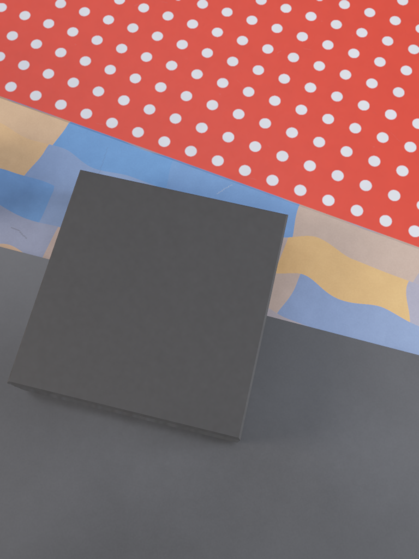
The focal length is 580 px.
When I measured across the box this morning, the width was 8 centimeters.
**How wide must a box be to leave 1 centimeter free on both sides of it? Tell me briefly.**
That comes to 10 centimeters.

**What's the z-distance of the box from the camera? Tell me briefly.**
That's 20 centimeters.

